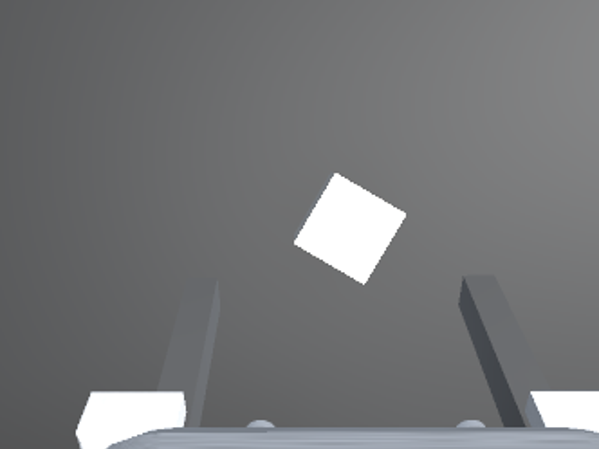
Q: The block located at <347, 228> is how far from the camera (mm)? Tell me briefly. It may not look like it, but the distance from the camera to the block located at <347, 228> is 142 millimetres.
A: 142 mm.
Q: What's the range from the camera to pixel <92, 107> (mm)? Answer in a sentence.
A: The depth is 159 mm.
